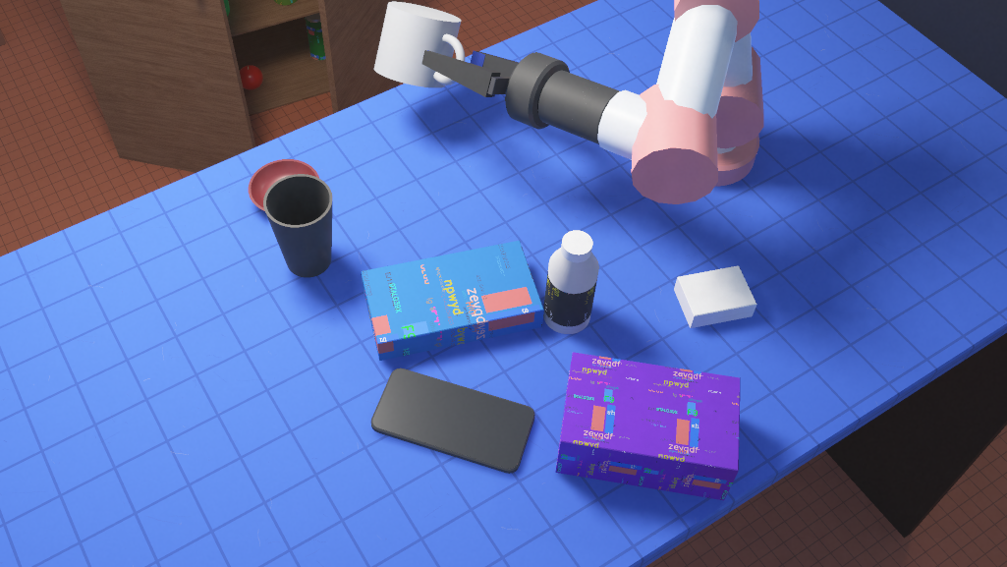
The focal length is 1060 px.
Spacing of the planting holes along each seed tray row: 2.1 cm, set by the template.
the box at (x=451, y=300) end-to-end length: 17.7 cm
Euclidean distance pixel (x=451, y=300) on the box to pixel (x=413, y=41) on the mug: 29.9 cm
